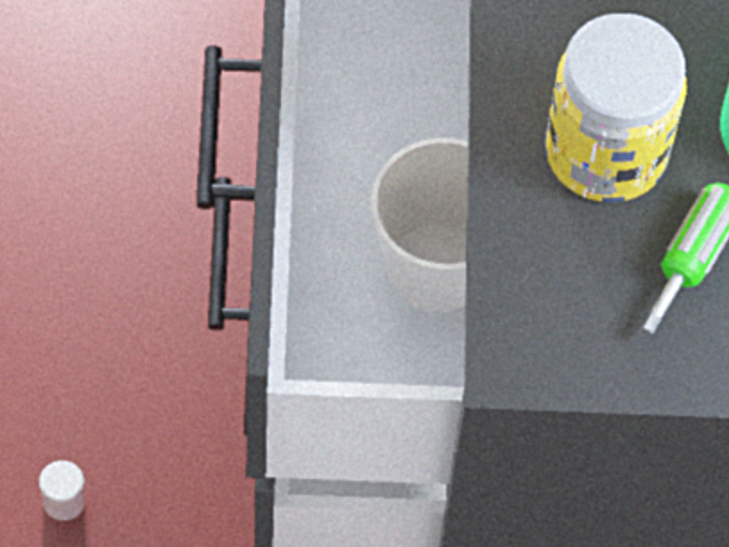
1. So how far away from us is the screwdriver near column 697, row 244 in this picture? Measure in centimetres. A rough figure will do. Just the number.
172
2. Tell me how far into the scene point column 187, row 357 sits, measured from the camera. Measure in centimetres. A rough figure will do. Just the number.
227
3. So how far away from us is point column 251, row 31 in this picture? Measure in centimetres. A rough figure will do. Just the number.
239
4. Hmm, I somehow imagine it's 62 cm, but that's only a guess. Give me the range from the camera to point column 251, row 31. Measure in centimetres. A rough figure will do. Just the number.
239
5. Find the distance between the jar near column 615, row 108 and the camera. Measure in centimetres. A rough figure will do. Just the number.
167
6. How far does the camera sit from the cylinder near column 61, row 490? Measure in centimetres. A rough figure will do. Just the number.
218
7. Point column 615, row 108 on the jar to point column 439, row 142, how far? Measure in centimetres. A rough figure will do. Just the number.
21
